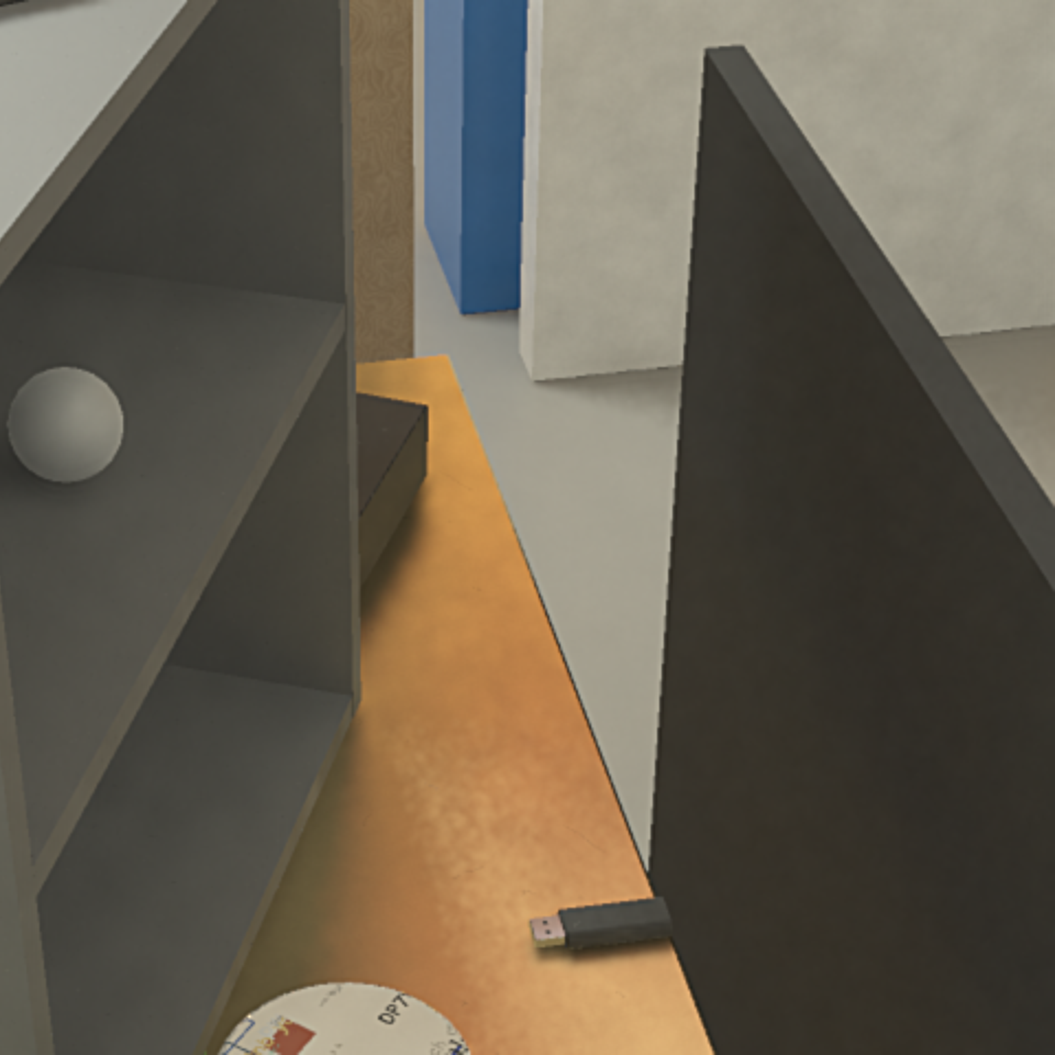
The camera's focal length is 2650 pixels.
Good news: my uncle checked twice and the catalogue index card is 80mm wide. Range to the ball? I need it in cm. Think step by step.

Physical size: about 3.8 cm
Edge pixels: (9, 424), (121, 424)
Size in pixels = 121 - 9 = 112 px
Depth = focal length * physical size / size in pixels = 2650 * 3.8 / 112 = 89.9 cm
